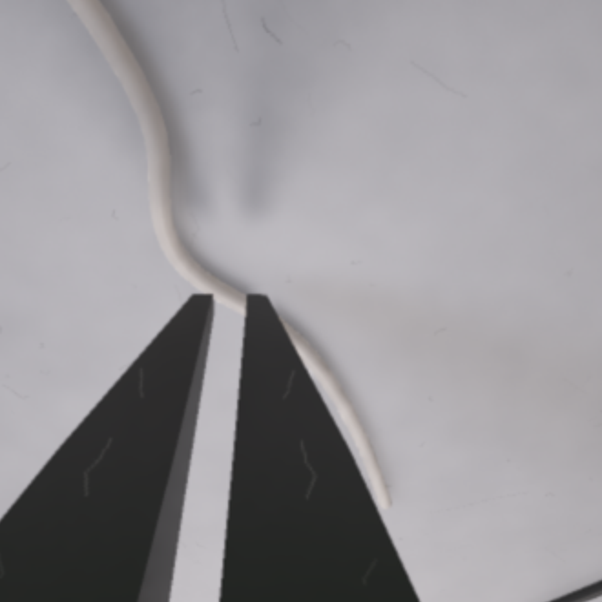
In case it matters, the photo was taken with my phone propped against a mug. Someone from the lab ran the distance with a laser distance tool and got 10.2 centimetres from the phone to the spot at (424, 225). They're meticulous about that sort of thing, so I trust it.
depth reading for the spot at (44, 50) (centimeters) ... 6.7
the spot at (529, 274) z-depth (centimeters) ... 11.5
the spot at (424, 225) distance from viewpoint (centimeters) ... 10.2
